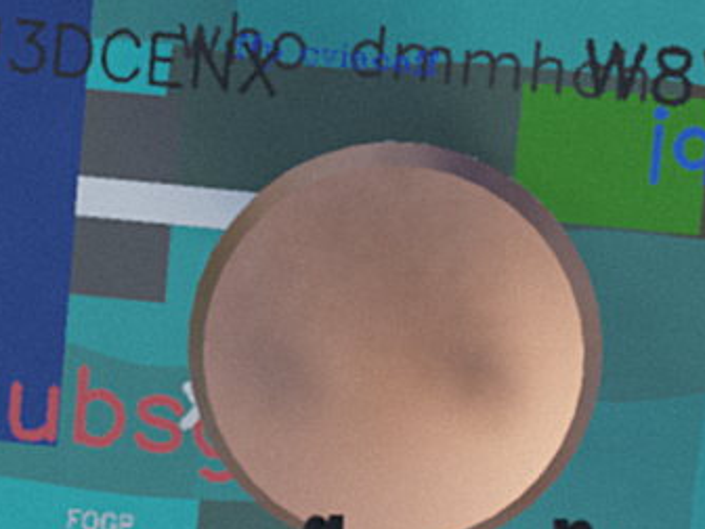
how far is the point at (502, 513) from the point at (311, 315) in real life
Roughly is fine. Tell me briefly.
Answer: Straight line: 2 inches.
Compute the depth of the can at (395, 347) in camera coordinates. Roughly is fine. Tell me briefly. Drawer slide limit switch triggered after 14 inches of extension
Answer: Maybe 6 inches.
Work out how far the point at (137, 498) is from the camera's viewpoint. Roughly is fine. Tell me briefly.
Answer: That's 11 inches.
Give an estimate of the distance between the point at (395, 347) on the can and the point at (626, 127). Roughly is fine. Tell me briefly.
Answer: That's roughly 5 inches.
